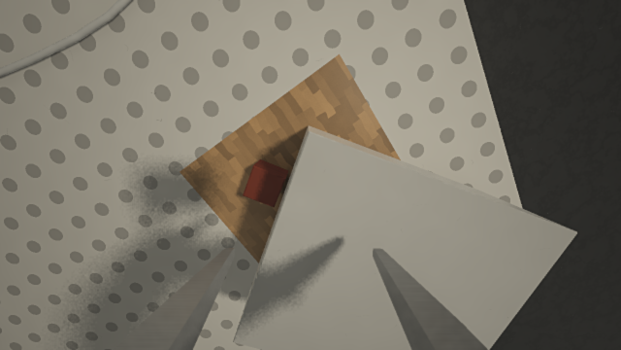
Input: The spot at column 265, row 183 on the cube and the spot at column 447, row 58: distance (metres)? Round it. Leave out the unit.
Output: 0.21
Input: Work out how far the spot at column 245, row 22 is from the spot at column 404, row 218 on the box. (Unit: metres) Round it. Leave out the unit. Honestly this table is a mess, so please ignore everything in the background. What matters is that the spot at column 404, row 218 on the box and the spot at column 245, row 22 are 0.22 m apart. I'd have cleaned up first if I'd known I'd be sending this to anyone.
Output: 0.22
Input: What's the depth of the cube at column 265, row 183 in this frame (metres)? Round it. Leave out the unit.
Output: 0.21
